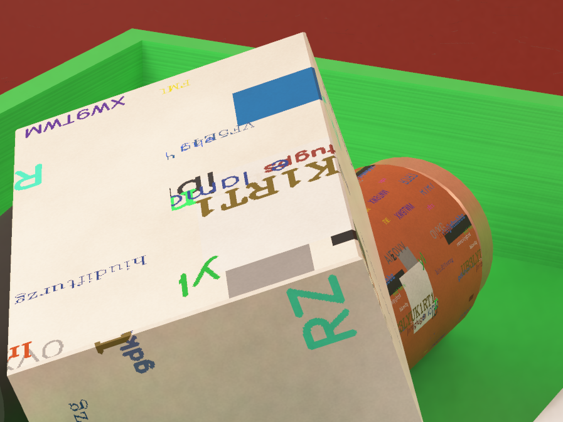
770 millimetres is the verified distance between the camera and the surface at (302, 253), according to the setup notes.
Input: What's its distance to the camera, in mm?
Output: 770 millimetres
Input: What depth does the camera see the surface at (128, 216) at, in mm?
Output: 835 millimetres
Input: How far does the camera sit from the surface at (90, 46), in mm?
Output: 1627 millimetres
